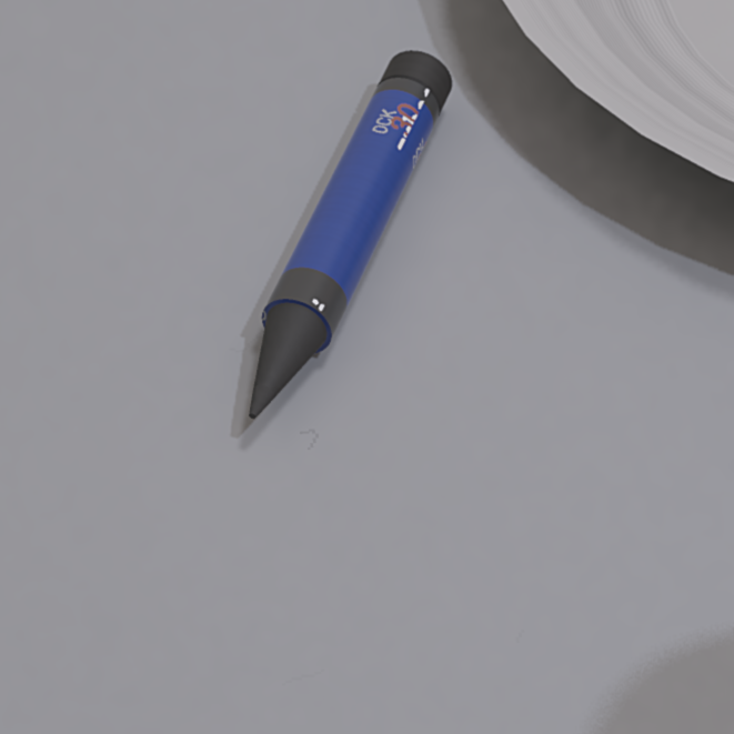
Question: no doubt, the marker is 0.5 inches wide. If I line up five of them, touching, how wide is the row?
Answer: 2.5 inches

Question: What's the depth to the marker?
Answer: 21.9 inches

